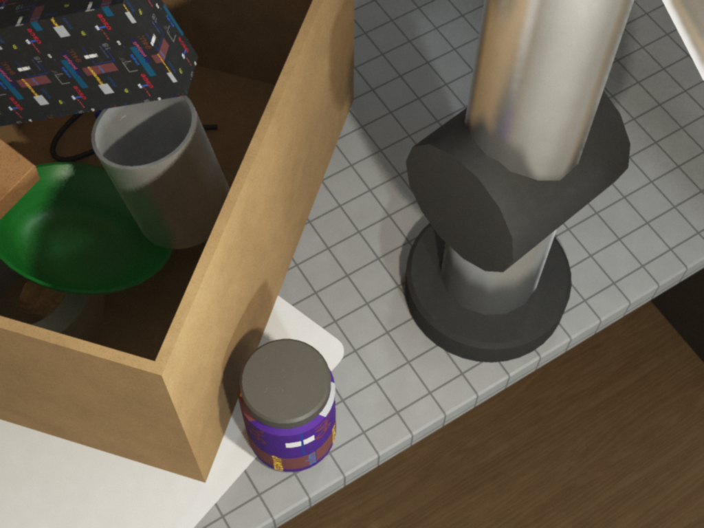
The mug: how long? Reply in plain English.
12 centimetres.
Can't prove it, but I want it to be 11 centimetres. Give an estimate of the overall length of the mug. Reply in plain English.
It's about 12 centimetres long.
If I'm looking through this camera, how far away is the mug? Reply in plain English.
I'd estimate 77 centimetres.
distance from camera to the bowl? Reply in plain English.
86 centimetres, roughly.
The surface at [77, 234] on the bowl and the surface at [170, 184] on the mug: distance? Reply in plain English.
13 centimetres or so.
